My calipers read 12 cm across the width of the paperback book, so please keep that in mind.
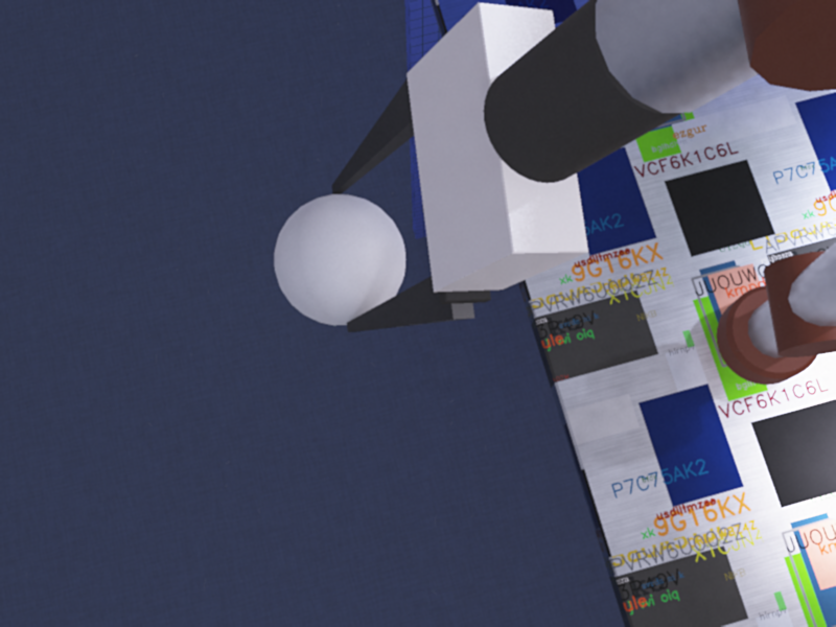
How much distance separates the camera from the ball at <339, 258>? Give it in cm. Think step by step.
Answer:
Real size ≈ 6.5 cm
Opposite edges: (281, 290), (394, 223)
Size in the image = √((394 − 281)² + (290 − 223)²) = 131 px
Focal length ≈ 1000 px
Depth = focal length × real size ÷ size in the image = 1000 × 6.5 ÷ 131 = 49.6 cm
